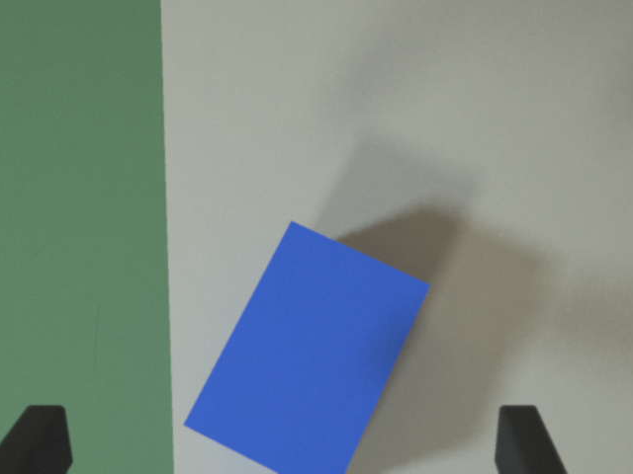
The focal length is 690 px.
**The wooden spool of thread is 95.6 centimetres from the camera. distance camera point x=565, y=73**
24.7 centimetres

